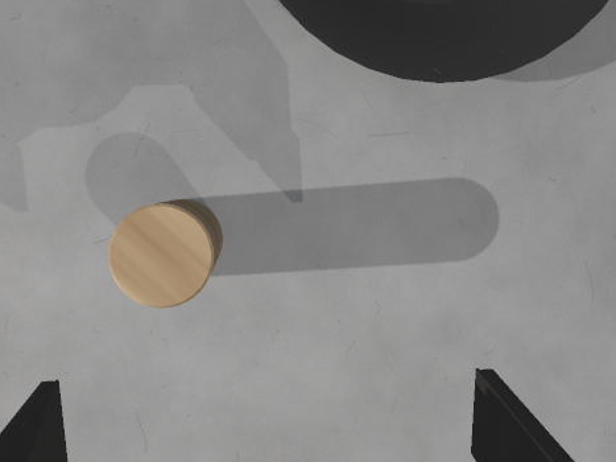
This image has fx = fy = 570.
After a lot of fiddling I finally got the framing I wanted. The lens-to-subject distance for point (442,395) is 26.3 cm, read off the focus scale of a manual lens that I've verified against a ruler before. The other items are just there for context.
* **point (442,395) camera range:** 26.3 cm
